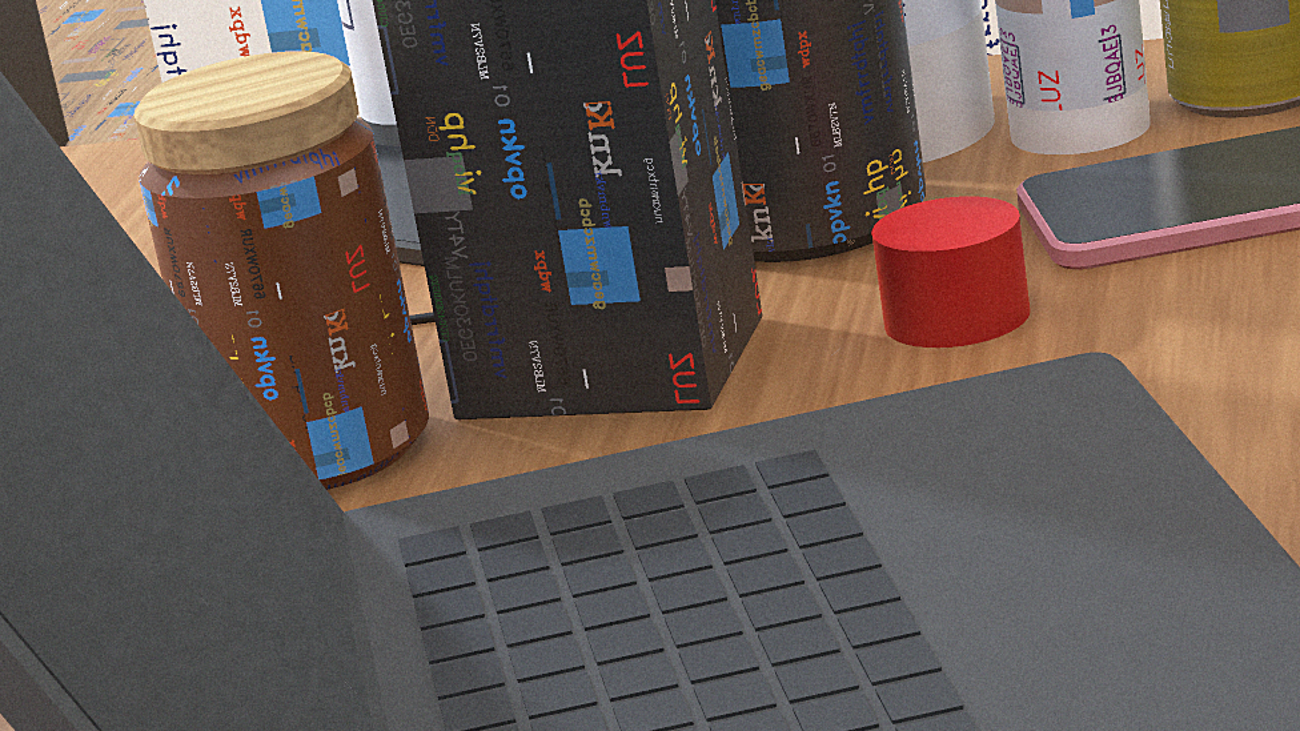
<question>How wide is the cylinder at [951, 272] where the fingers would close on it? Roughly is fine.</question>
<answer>4 centimetres</answer>
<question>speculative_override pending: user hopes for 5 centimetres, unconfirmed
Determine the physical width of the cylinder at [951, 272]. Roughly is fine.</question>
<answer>4 centimetres</answer>
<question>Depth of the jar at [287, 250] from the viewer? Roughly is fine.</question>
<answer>87 centimetres</answer>
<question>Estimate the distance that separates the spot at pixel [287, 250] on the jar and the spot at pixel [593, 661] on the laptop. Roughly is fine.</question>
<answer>17 centimetres</answer>
